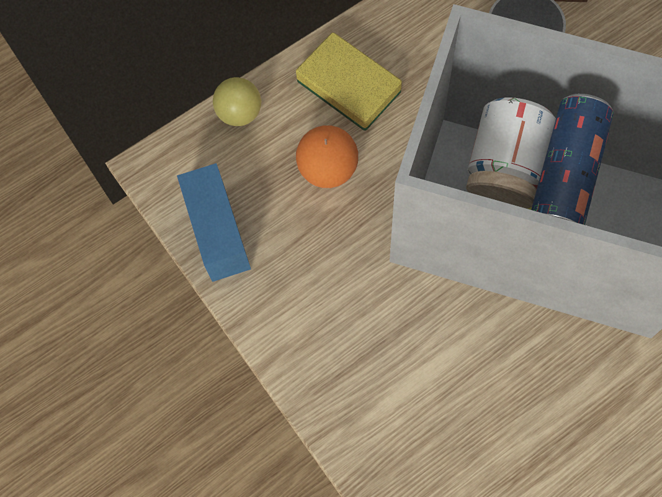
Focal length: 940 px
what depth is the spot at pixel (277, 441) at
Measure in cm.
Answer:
Around 167.5 centimetres
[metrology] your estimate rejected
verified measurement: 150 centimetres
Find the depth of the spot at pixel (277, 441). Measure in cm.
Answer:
150 centimetres
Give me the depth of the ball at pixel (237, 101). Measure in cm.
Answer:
Around 96.7 centimetres
